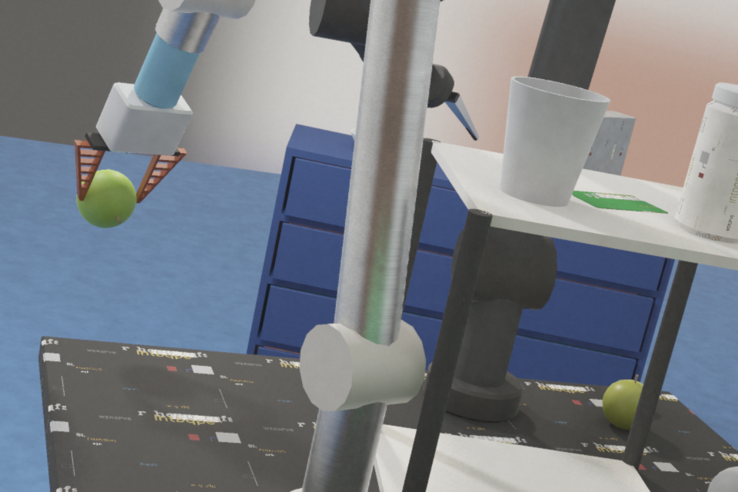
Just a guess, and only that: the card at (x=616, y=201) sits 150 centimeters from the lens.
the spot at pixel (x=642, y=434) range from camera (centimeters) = 138.8
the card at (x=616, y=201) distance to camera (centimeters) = 117.2
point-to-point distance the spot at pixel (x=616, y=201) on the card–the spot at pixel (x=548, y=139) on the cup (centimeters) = 13.5
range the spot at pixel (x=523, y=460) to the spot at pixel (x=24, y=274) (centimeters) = 288.5
